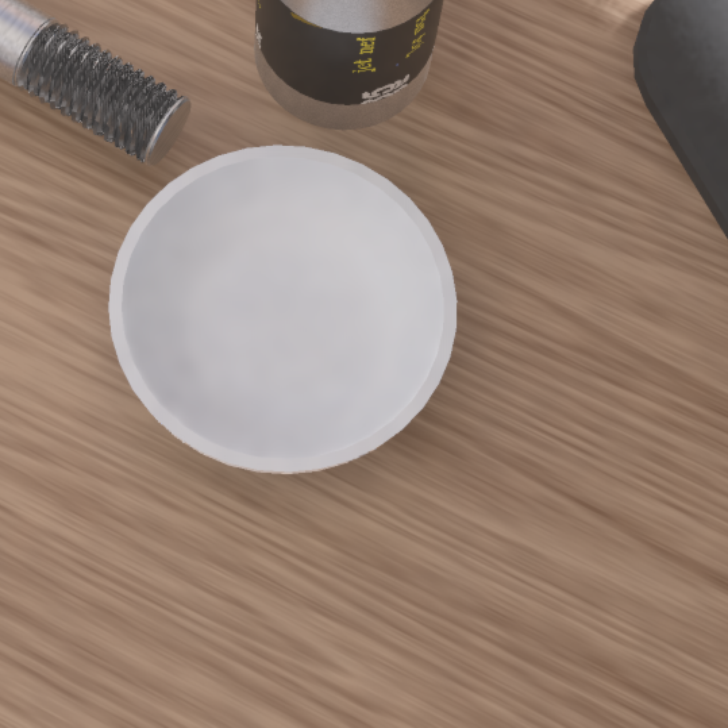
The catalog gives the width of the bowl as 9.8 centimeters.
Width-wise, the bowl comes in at 9.8 centimeters.
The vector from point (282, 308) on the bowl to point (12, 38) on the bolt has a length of 11.3 centimeters.
